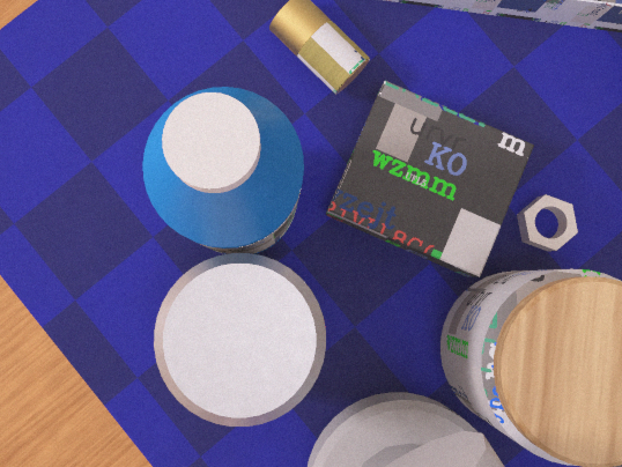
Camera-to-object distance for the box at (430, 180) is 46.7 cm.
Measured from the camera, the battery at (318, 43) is 47.3 cm away.
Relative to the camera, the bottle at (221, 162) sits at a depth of 28.3 cm.
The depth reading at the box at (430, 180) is 46.7 cm.
